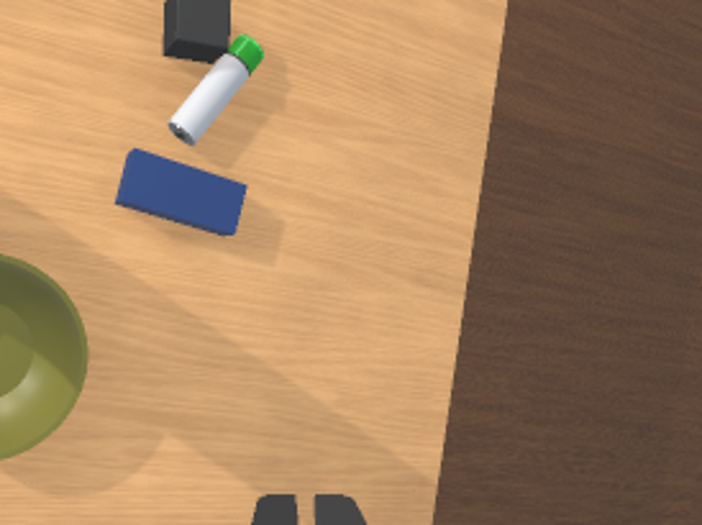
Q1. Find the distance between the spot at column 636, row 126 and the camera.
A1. About 145.2 centimetres from the camera.

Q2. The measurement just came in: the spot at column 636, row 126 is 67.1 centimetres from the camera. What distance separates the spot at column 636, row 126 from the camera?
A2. The stated value is 67.1 centimetres.

